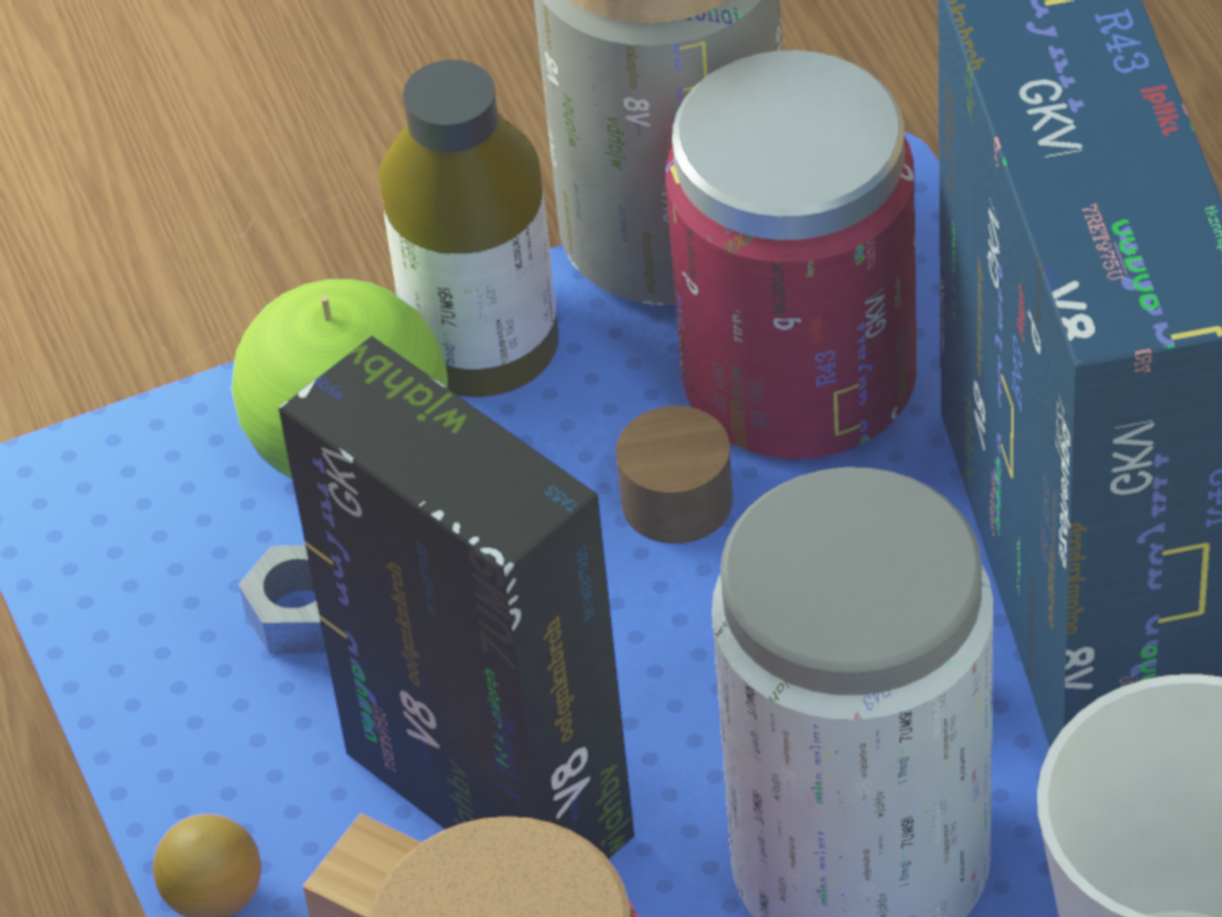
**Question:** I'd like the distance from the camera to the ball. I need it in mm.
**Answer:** 1263 mm

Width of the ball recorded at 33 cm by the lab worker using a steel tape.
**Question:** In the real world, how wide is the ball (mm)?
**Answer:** It looks closer to 33 mm, so I'd double-check that 33 cm.

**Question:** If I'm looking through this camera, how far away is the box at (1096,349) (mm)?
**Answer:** 1163 mm

